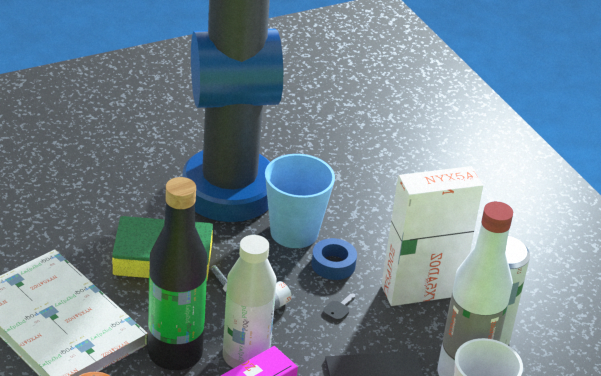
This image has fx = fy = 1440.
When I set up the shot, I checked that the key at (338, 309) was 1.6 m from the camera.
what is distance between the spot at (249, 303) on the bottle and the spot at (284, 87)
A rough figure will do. 0.5 m
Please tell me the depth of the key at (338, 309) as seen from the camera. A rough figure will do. 1.6 m
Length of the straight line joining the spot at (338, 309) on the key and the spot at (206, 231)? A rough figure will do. 0.2 m
